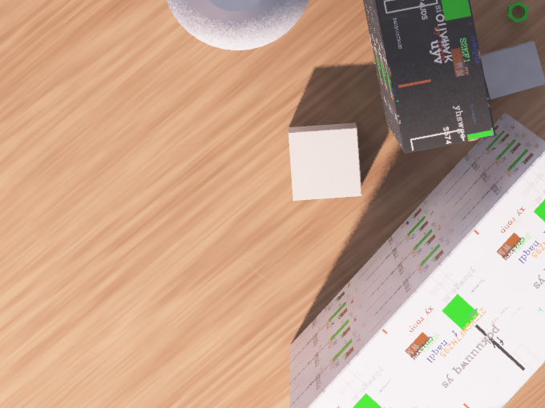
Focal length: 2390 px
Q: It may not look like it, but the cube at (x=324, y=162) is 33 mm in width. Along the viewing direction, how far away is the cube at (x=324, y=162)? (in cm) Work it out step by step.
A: Physical size: about 3.3 cm (your figure)
Endpoints: (291, 164), (358, 159)
Size in the image = sqrt((358 - 291)^2 + (164 - 159)^2) = 67 px
Depth = focal length * physical size / size in the image = 2390 * 3.3 / 67 = 117.7 cm
